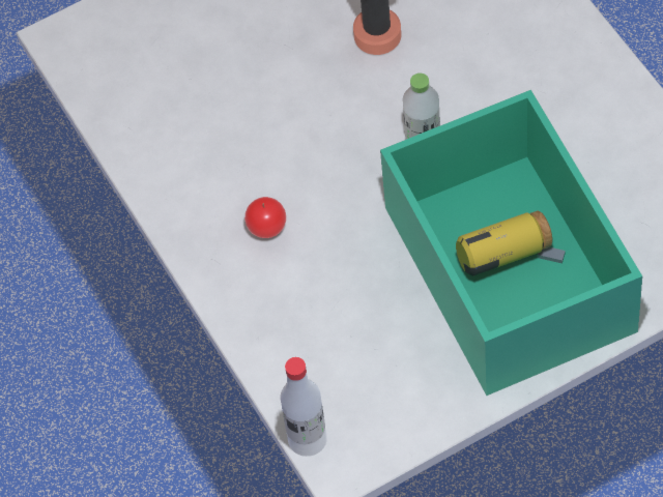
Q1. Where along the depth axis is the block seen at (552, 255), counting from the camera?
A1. around 3.8 meters

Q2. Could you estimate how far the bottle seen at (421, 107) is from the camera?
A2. around 3.8 meters

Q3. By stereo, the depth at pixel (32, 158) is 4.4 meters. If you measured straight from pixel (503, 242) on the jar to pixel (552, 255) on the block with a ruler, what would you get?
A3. around 0.1 meters

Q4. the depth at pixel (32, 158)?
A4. 4.4 meters

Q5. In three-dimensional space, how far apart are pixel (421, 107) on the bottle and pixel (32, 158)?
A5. around 1.1 meters

